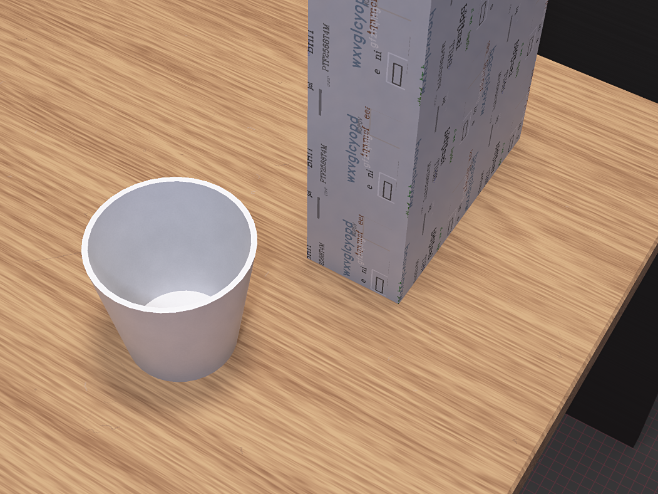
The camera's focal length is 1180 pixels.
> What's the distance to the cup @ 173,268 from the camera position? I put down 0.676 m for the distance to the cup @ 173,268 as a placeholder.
Roughly 0.657 m.
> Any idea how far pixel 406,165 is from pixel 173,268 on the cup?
Roughly 0.154 m.
